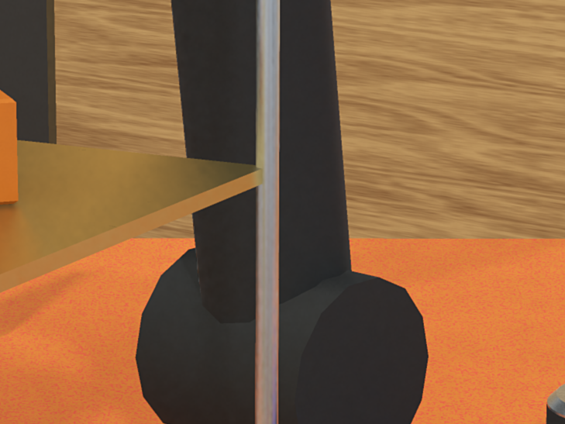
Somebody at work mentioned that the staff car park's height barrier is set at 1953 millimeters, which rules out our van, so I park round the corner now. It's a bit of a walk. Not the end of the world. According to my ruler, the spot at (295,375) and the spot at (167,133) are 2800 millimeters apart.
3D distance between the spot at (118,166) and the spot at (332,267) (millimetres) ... 180
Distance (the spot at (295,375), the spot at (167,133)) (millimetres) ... 2800
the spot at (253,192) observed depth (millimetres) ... 1024
